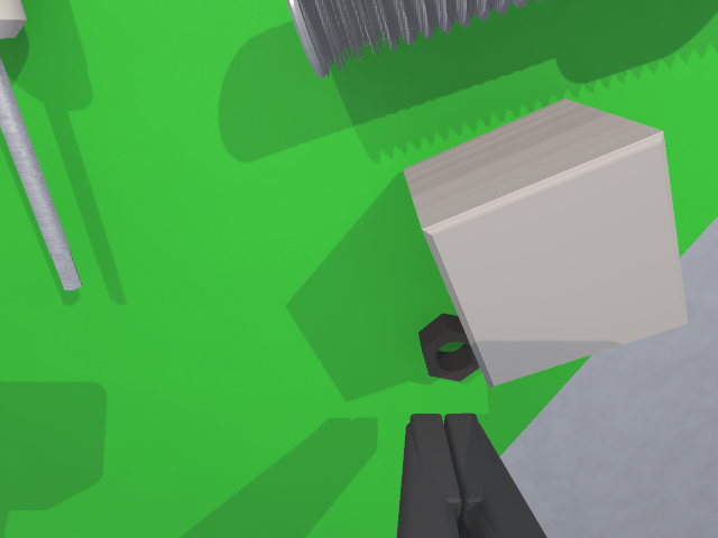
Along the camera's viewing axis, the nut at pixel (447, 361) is 0.127 m out.
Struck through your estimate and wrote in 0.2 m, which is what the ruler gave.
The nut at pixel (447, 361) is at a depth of 0.2 m.
